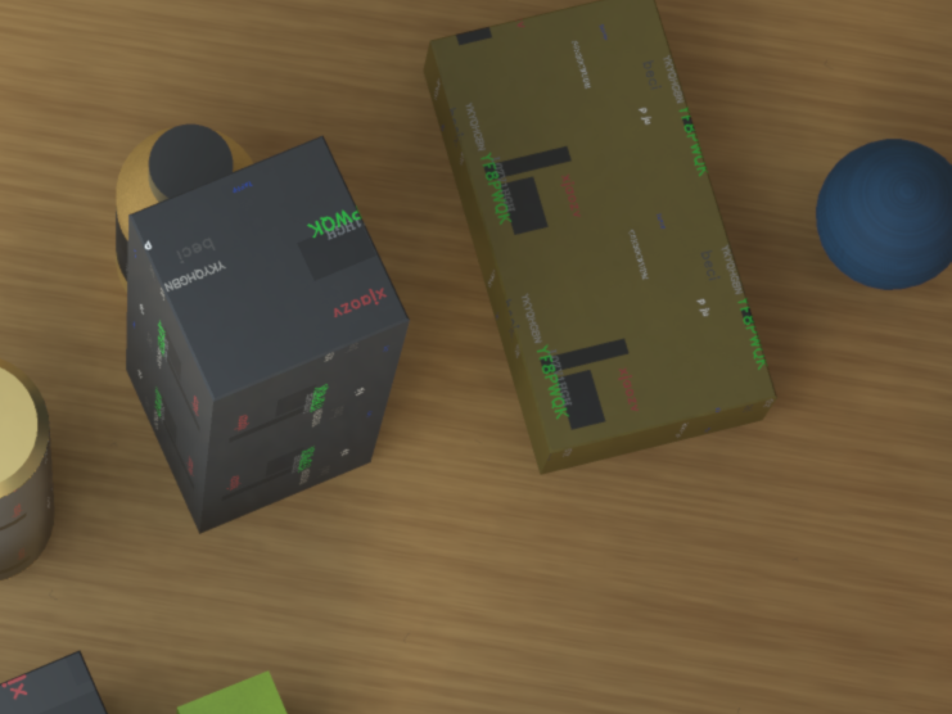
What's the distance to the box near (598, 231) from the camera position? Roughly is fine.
Somewhere near 1.4 m.

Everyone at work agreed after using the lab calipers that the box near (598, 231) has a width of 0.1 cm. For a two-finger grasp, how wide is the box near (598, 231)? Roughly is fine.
0.1 cm can't be right. It looks like about 0.1 m.

